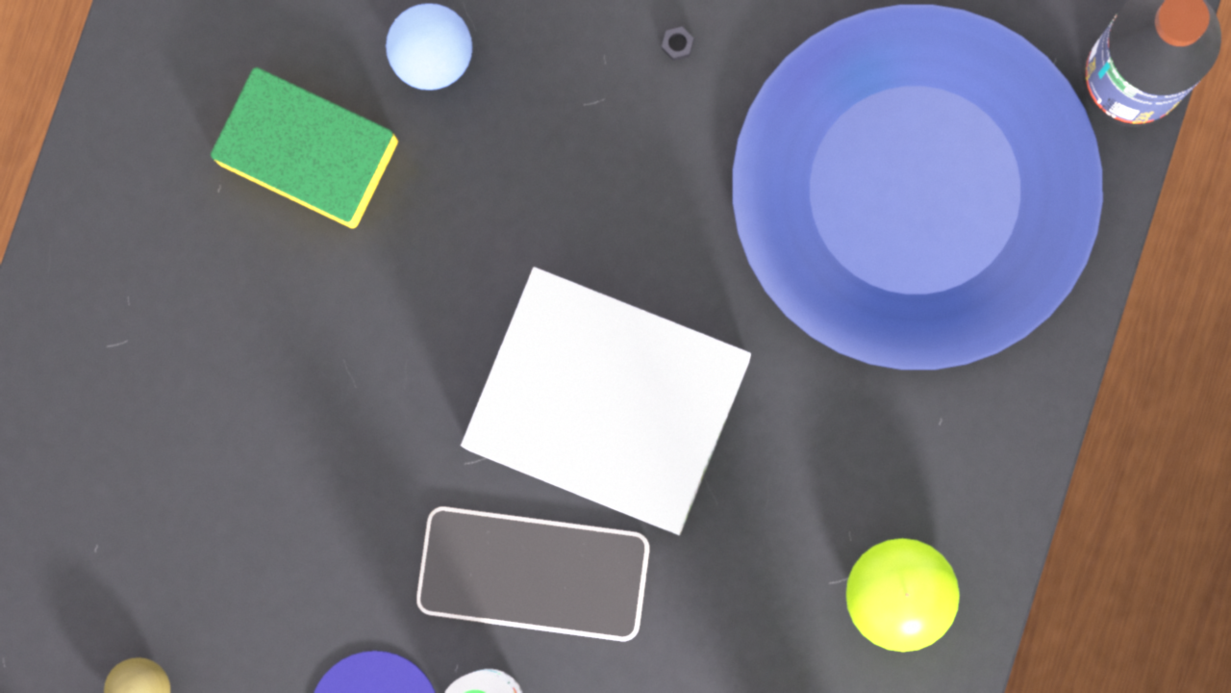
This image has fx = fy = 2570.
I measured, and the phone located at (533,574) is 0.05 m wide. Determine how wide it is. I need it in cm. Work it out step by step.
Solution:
Actual size = 5.0 cm (given)
No estimate is needed, so the answer is 5.0 cm.
